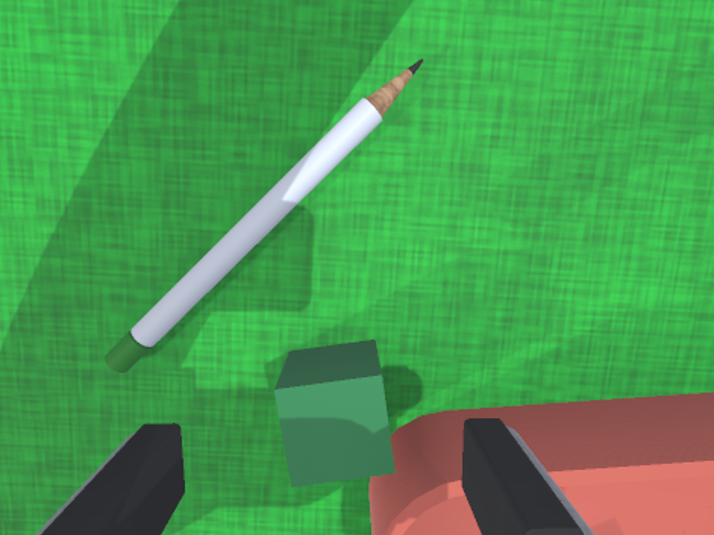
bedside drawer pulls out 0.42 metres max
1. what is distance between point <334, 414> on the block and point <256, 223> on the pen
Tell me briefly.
Straight line: 0.061 metres.
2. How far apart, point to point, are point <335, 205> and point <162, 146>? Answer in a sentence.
It's about 0.058 metres.
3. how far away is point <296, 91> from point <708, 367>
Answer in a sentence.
The distance is about 0.17 metres.
